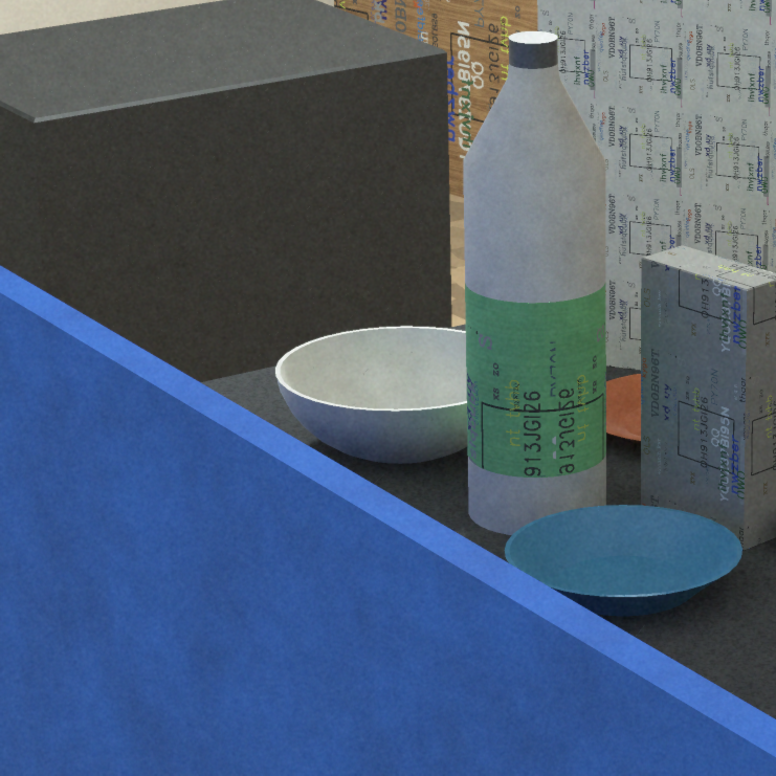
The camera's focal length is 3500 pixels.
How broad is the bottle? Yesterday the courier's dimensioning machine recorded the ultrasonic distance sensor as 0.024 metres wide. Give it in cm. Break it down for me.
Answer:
Distance ≈ 216.1 cm
Edge pixels: (465, 283), (605, 282)
Size in the image = sqrt((605 - 465)^2 + (283 - 282)^2) = 140 px
Physical size = distance * size in the image / focal length = 216.1 * 140 / 3500 = 8.6 cm
